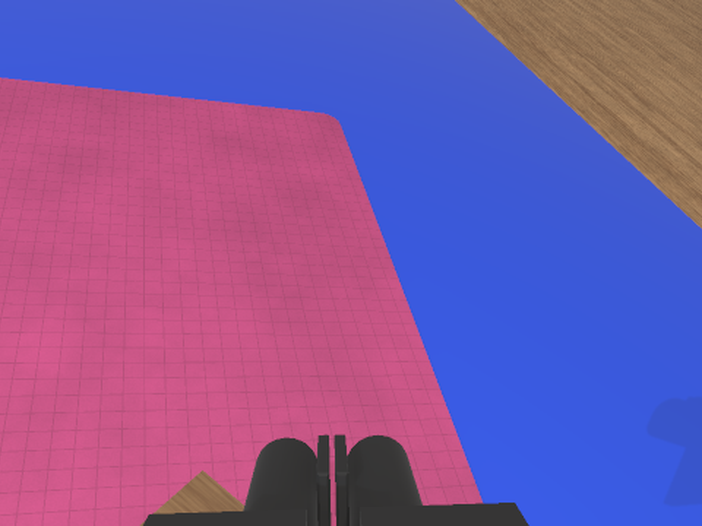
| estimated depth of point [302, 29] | 694 millimeters |
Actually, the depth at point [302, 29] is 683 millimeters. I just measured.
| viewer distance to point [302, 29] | 683 millimeters |
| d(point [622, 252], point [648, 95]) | 2300 millimeters |
